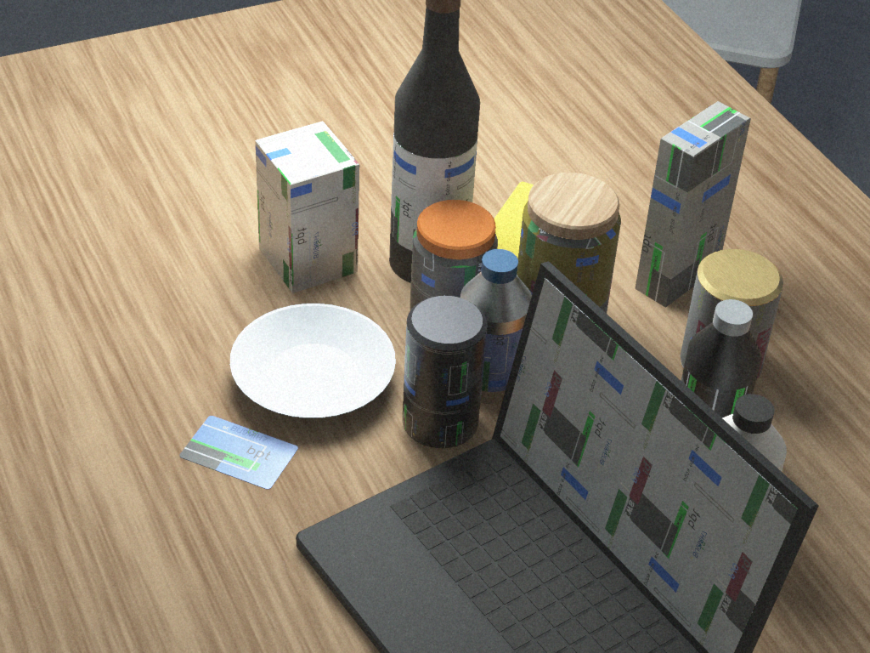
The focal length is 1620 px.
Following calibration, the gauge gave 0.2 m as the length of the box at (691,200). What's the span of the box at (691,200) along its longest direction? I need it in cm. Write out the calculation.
Actual size = 20.0 cm (given)
No estimate is needed, so the answer is 20.0 cm.
